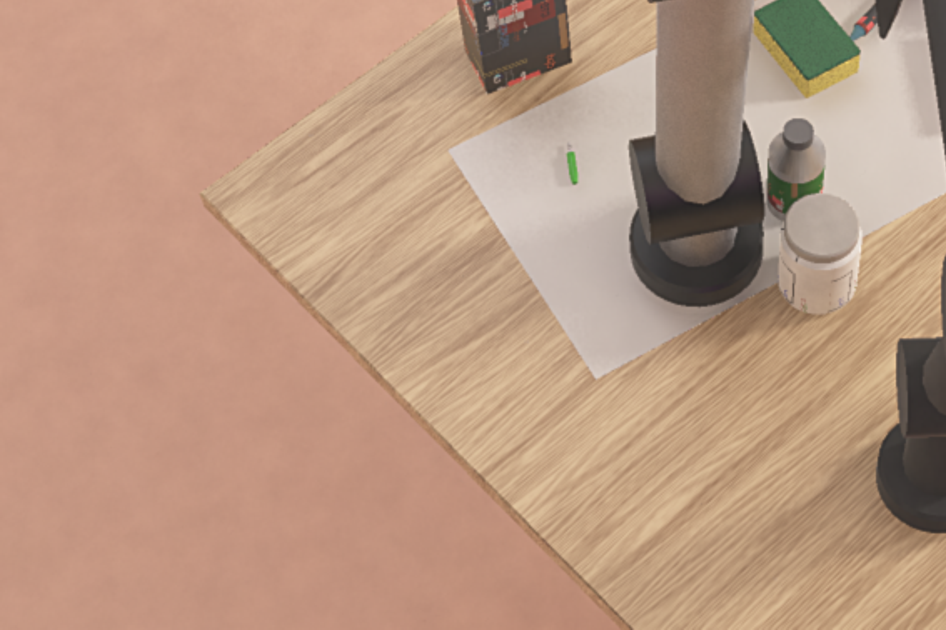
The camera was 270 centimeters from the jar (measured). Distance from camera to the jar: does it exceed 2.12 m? yes
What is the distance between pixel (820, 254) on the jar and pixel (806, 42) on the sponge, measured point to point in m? 0.43 m
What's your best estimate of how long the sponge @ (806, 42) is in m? 0.16 m
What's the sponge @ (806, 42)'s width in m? 0.11 m
